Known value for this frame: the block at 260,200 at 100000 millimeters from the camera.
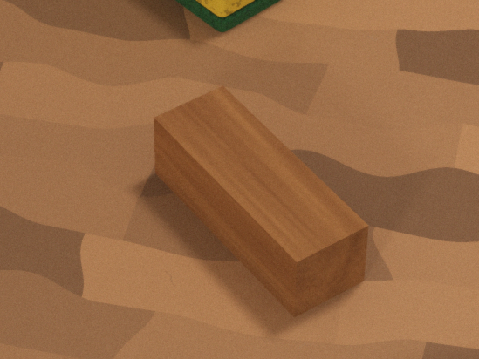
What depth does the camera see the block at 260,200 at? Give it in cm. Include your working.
100000 millimeters can't be right, so I'll go by the picture.
Actual size ~ 3.6 cm
Edge pixels: (218, 237), (299, 160)
Size in the image = sqrt((299 - 218)**2 + (237 - 160)**2) = 112 px
Focal length ~ 1990 px
Distance from the camera = focal length * actual size / size in the image = 1990 * 3.6 / 112 = 64.0 cm
